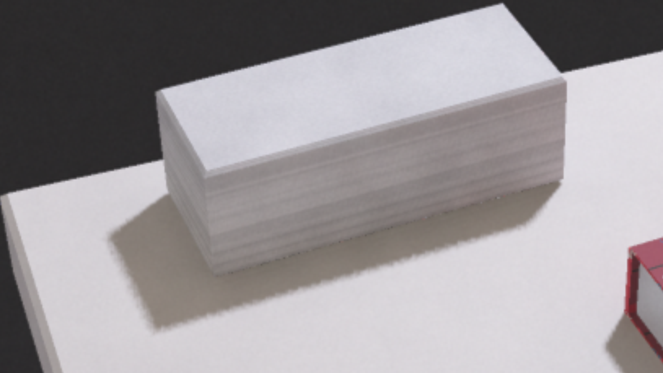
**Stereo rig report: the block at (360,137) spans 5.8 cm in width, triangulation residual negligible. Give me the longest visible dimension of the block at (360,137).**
~12.6 cm

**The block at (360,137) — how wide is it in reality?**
5.8 cm

